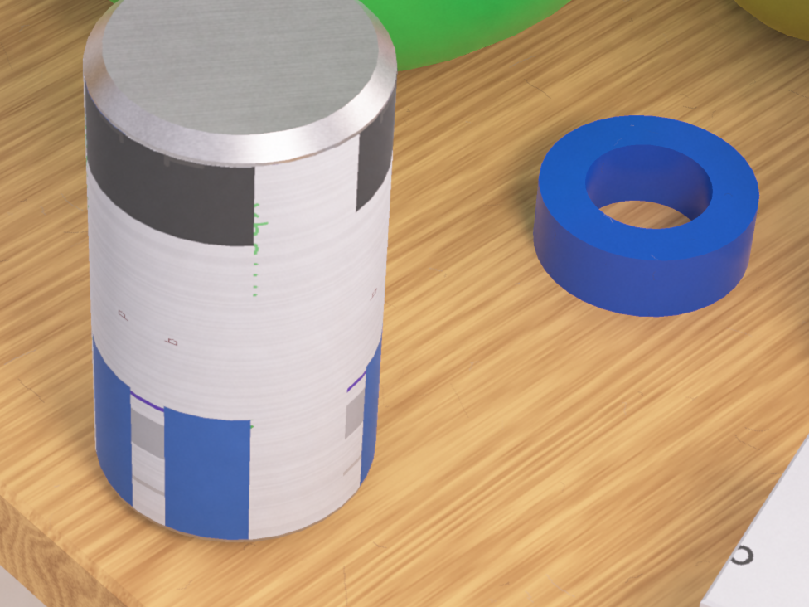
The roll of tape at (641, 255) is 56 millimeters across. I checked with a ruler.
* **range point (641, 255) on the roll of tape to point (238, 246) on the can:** 154 millimeters
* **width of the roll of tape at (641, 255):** 56 millimeters
